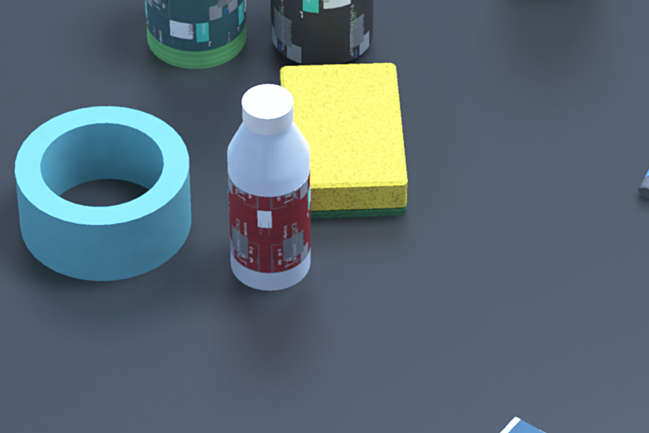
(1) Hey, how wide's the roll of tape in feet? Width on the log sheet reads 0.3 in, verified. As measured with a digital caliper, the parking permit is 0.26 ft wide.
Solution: I think there's been a mix-up: it looks like 0.3 ft, not 0.3 in.
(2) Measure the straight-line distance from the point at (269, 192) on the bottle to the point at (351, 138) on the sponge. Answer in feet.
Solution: 0.4 ft
